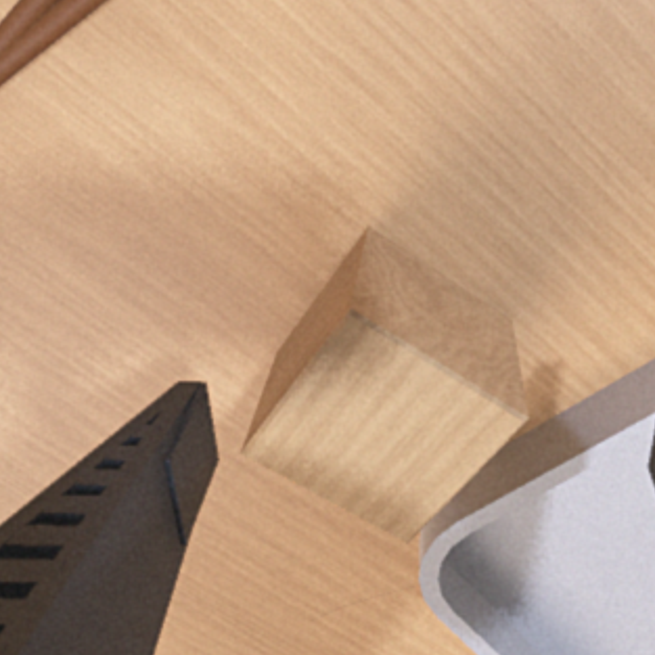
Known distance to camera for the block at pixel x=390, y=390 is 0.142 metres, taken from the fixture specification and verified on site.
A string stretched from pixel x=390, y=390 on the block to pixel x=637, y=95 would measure 0.078 metres.
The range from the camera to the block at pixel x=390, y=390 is 0.142 metres.
